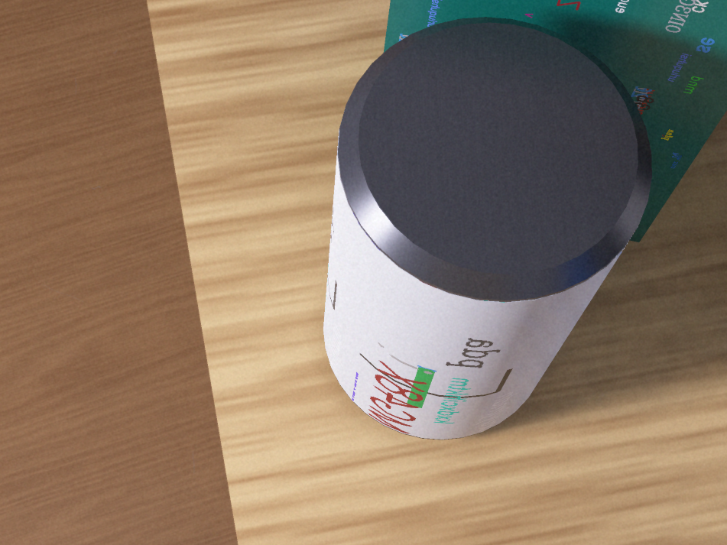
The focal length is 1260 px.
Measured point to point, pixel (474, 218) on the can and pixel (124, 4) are 100.3 cm apart.
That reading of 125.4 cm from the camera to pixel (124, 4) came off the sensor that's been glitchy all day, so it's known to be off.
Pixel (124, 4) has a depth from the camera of 119.5 cm.
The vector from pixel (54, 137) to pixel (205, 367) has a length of 25.9 cm.
